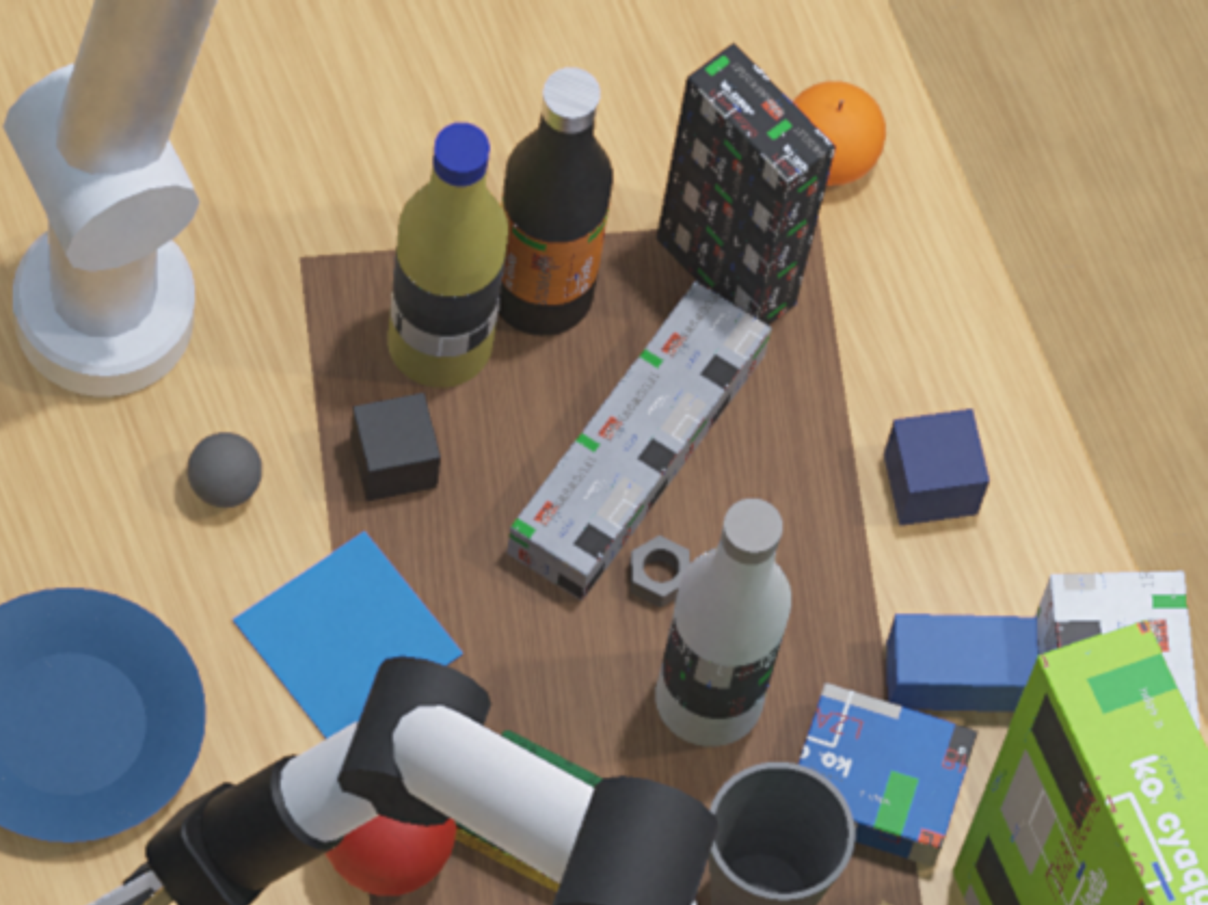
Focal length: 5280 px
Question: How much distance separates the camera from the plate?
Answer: 2.92 m

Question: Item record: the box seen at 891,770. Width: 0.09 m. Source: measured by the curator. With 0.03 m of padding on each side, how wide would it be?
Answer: 0.15 m

